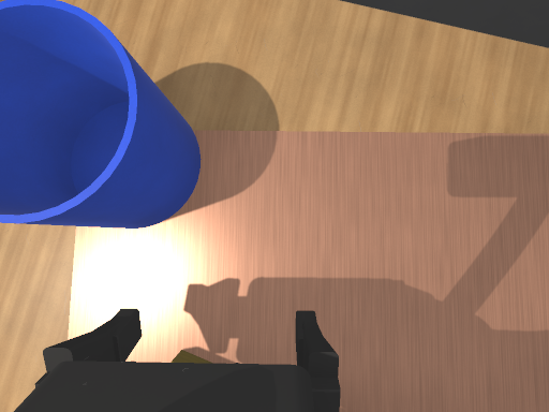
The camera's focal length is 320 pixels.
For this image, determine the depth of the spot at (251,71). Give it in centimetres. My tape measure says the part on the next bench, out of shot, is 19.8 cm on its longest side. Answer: Approximately 21.1 cm
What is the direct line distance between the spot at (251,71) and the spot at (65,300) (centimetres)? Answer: Approximately 18.9 cm
